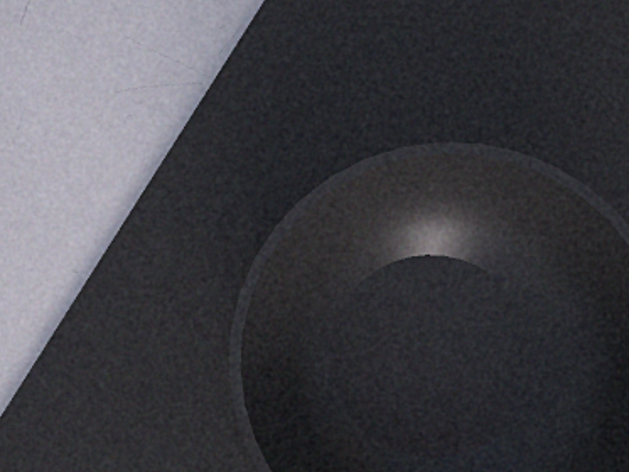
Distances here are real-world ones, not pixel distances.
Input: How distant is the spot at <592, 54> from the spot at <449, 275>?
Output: about 8 cm
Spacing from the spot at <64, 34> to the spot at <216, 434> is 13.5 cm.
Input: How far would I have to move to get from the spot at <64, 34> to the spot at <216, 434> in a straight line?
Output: 13.5 cm
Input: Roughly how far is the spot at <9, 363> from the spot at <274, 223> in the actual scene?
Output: about 9.4 cm
